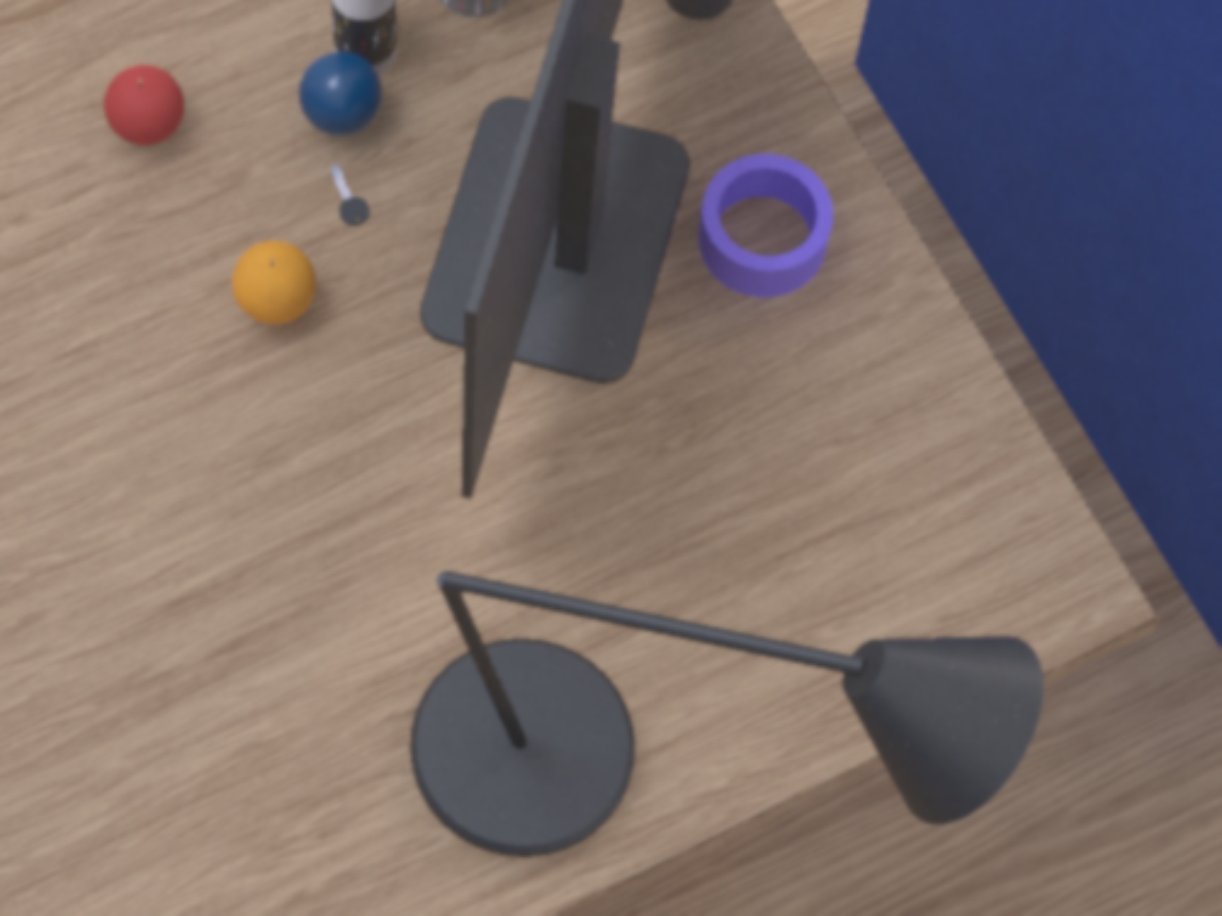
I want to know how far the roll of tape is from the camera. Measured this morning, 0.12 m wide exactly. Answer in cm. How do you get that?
Physical size ≈ 12.0 cm (your figure)
Edge pixels: (700, 225), (829, 225)
Size in the image = 829 − 700 = 129 px
Focal length ≈ 3440 px
Distance from the camera = focal length × physical size ÷ size in the image = 3440 × 12.0 ÷ 129 = 320.0 cm
